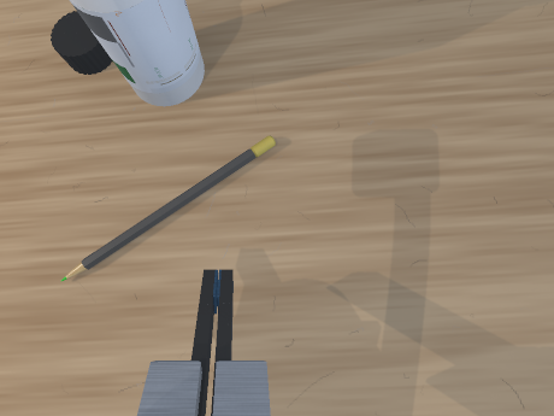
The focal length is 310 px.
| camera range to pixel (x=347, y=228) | 0.179 m |
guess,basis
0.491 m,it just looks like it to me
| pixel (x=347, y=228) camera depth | 0.179 m |
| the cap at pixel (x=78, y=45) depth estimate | 0.178 m |
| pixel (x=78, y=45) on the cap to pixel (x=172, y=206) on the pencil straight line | 0.119 m |
